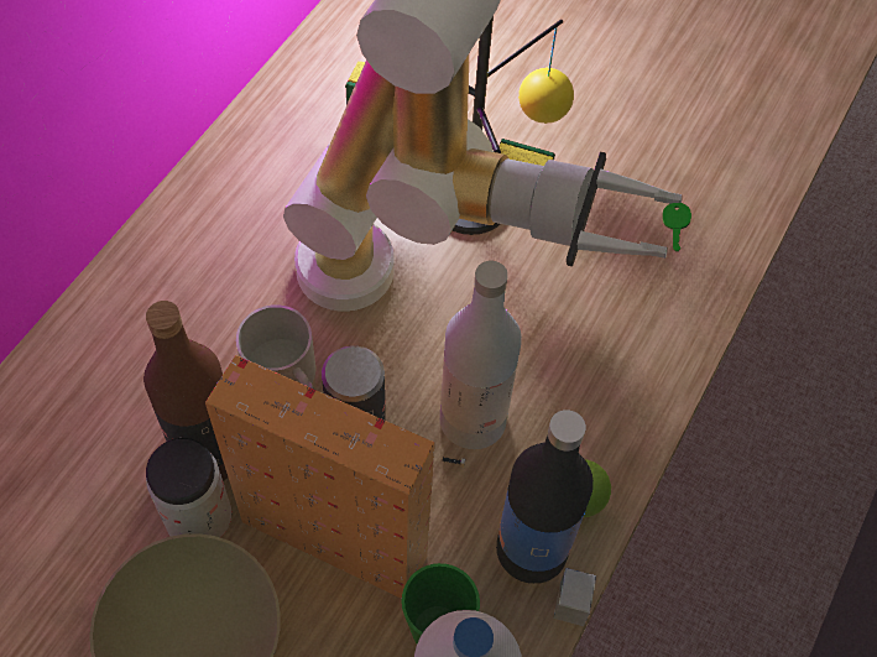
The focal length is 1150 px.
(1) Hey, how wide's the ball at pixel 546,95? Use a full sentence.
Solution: The width across the ball at pixel 546,95 works out to 6.4 centimetres.
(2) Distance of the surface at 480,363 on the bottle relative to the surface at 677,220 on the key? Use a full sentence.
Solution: A string stretched from the surface at 677,220 on the key to the surface at 480,363 on the bottle would measure 23.1 centimetres.
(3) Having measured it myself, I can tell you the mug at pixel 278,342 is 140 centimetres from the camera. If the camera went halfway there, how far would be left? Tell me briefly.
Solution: Going by the figure you gave, it's 70 centimetres.
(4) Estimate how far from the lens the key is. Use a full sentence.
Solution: The distance between the lens and the key is 108.7 centimetres.
